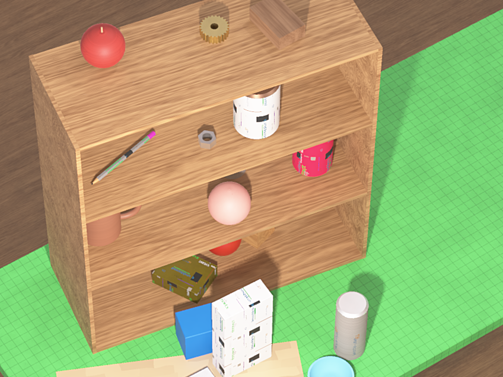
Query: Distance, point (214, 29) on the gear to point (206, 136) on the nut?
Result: 0.2m
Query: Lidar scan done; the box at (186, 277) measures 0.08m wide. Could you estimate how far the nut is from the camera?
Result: 3.48m
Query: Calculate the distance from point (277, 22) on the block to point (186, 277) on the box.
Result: 0.54m
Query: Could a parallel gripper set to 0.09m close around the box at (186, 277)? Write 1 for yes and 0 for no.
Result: 1
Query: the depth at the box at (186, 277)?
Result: 3.72m
